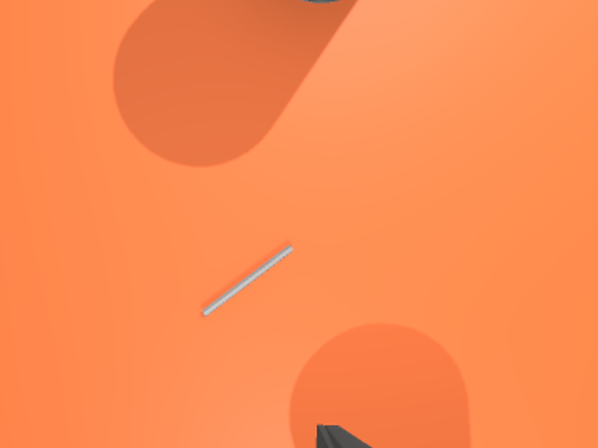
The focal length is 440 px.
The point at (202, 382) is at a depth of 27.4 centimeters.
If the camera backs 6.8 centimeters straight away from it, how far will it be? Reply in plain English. It works out to 34.2 centimeters.
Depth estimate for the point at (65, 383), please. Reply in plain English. 25.1 centimeters from the camera.
